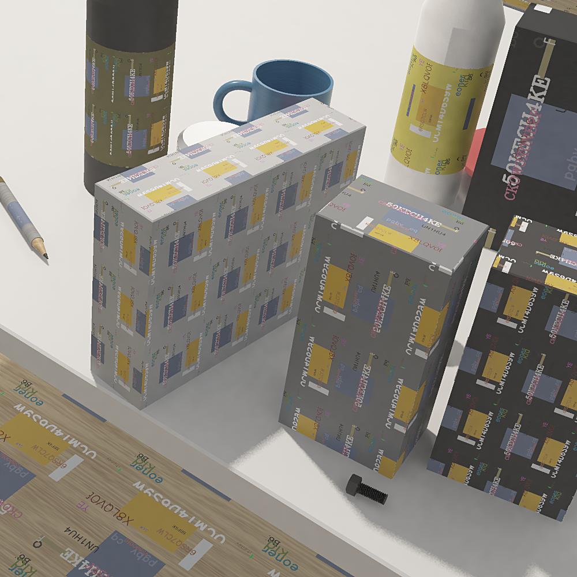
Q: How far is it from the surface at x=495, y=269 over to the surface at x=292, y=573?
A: 120.5 cm.
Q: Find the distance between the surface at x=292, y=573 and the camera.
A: 168.9 cm.
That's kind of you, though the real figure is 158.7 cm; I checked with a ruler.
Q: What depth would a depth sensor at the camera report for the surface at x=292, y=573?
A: 158.7 cm.
